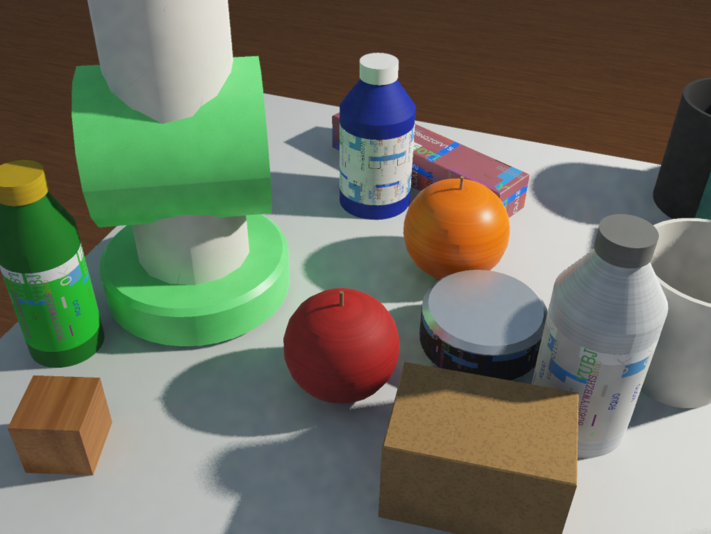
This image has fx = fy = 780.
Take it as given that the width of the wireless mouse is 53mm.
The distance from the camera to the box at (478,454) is 395mm.
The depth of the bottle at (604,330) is 408mm.
